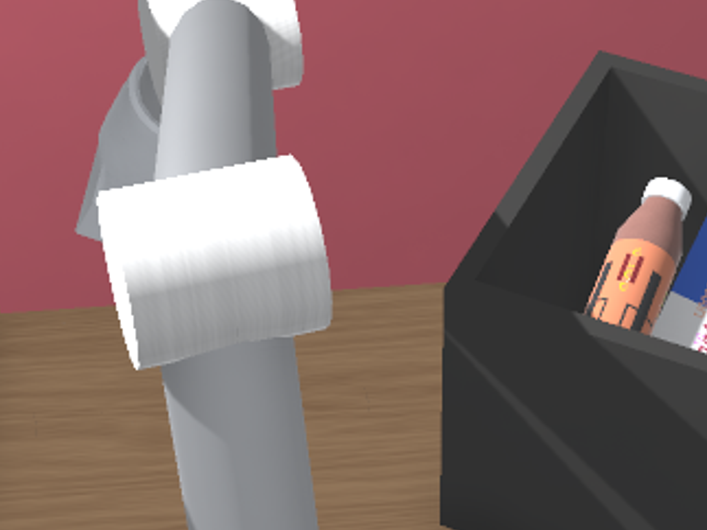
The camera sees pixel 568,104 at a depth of 1286 mm.
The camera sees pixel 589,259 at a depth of 1424 mm.
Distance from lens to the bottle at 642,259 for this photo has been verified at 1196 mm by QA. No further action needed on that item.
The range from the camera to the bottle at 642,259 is 1196 mm.
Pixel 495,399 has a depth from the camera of 1201 mm.
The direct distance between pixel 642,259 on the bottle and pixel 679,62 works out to 469 mm.
